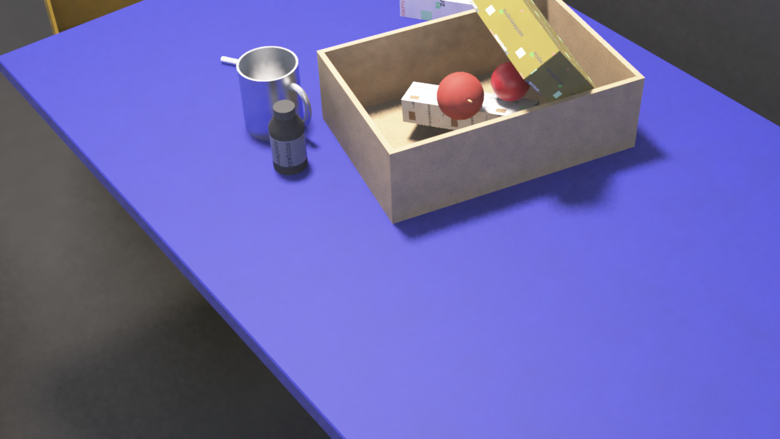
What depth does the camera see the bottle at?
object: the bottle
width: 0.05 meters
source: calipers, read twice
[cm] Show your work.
Actual size ~ 5.0 cm (as stated)
Edges: (269, 139), (305, 135)
Size in the image = sqrt((305 - 269)**2 + (139 - 135)**2) = 36 px
Focal length ~ 1100 px
Depth = focal length * actual size / size in the image = 1100 * 5.0 / 36 = 152.8 cm
